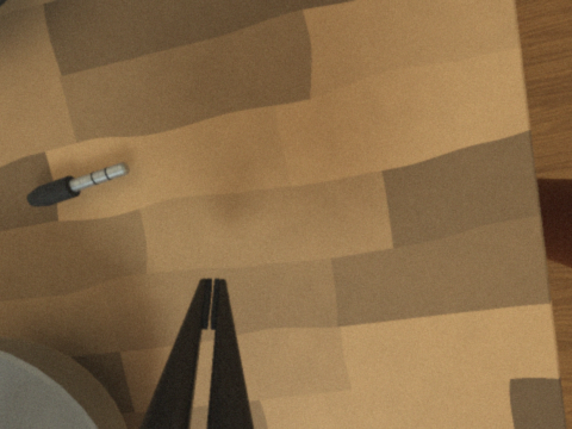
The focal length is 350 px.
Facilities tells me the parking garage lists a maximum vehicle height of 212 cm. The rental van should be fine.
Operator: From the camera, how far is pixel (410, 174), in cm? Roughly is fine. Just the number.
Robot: 16
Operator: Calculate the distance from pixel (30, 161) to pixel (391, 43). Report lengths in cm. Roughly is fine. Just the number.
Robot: 18
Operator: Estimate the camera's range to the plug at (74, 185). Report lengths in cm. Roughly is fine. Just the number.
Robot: 16
